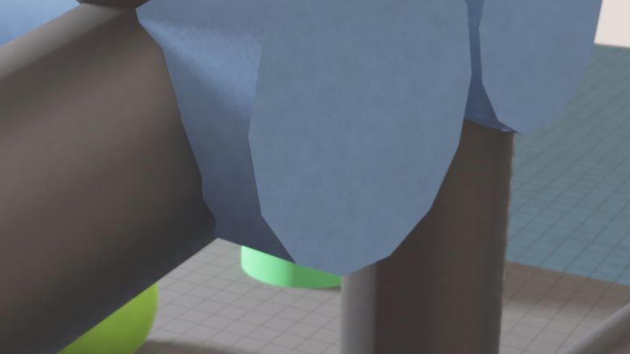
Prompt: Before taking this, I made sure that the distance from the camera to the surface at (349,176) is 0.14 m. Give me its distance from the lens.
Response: 0.14 m.

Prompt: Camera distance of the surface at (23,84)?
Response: 0.126 m.

